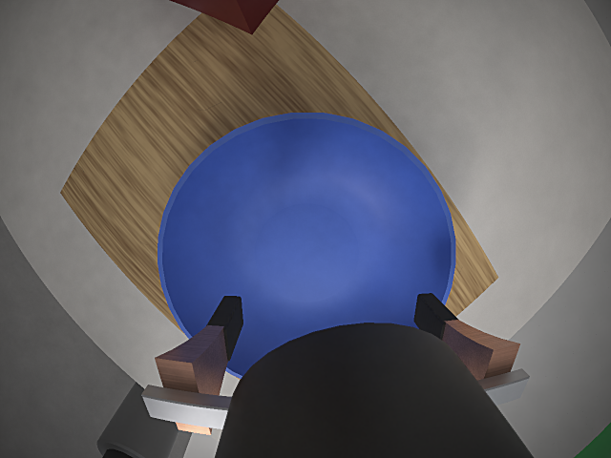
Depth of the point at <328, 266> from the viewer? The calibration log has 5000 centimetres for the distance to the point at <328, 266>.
I think there's been a mix-up: it looks like 17.7 centimetres, not 5000 centimetres.
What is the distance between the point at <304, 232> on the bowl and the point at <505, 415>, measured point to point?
about 198.1 centimetres
